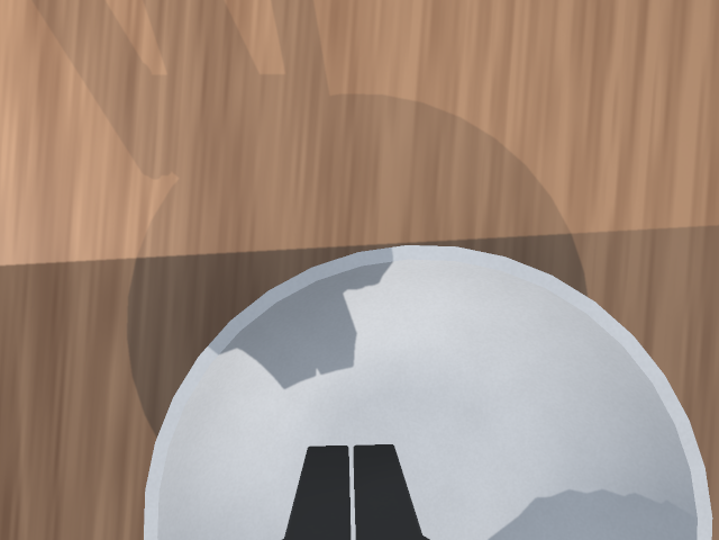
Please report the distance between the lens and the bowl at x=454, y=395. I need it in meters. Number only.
0.144
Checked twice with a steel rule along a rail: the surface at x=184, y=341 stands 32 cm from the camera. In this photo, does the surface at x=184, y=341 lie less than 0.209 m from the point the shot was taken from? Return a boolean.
False
